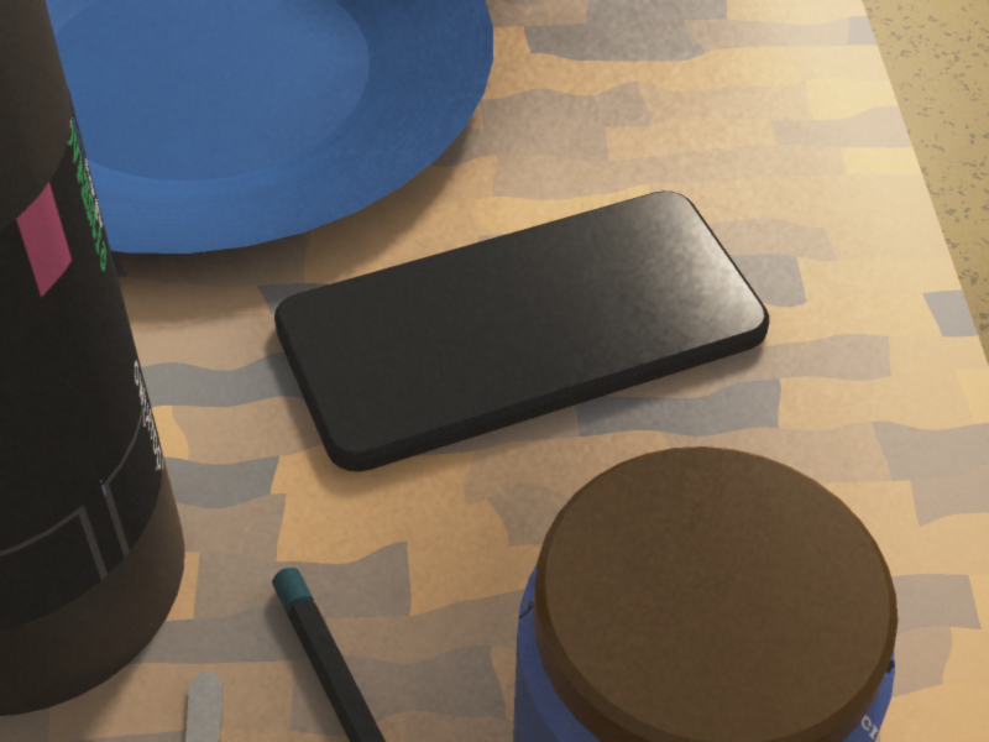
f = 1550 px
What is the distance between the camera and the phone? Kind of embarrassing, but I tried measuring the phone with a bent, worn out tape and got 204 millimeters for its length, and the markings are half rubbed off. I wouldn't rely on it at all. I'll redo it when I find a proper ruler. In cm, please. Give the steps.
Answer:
Physical size ≈ 14.1 cm
Opposite edges: (301, 391), (729, 256)
Size in the image = sqrt((729 - 301)^2 + (391 - 256)^2) = 449 px
Depth = focal length * physical size / size in the image = 1550 * 14.1 / 449 = 48.7 cm
